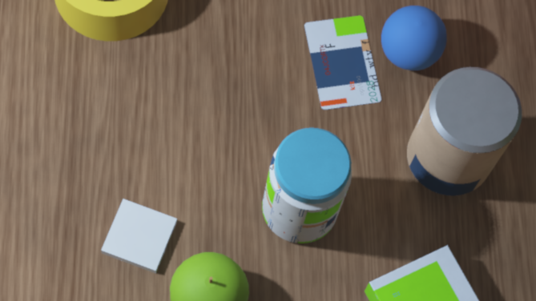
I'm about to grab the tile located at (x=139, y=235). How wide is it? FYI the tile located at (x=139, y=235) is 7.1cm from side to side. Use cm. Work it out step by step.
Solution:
True size = 7.1 cm (your figure)
Answer: 7.1 cm
